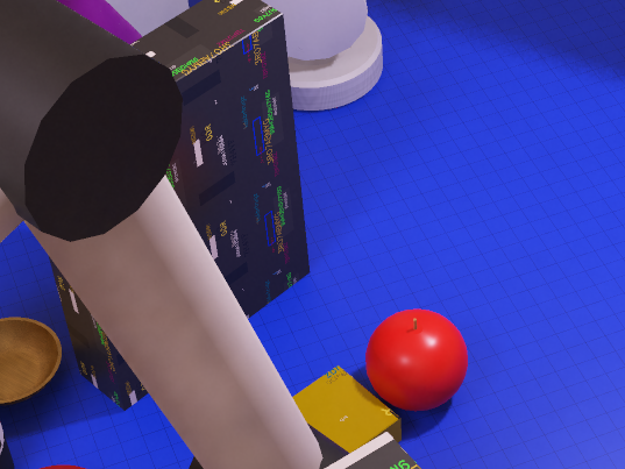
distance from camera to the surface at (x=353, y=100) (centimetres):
153.1
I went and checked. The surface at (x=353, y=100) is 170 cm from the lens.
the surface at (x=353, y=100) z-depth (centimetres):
170
